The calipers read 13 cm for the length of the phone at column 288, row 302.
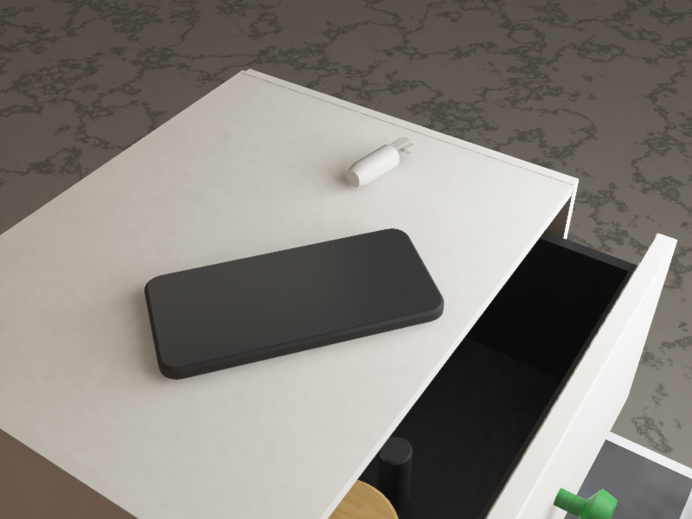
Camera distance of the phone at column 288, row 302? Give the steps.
True size ≈ 13.0 cm (from the question)
Edges: (152, 331), (427, 270)
Size in the image = √((427 − 152)² + (331 − 270)²) = 282 px
Focal length ≈ 870 px
Distance from the camera = focal length × true size / size in the image = 870 × 13.0 / 282 = 40.1 cm
